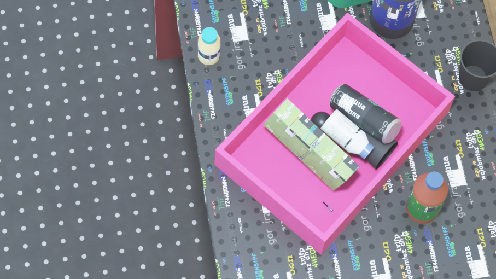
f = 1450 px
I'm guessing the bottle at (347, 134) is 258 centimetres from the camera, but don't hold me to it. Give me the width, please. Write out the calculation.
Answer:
Depth ≈ 264.7 cm
Opposite edges: (340, 145), (356, 126)
Size in the image = √((356 − 340)² + (145 − 126)²) = 25 px
Real size = depth × size in the image / focal length = 264.7 × 25 / 1450 = 4.6 cm
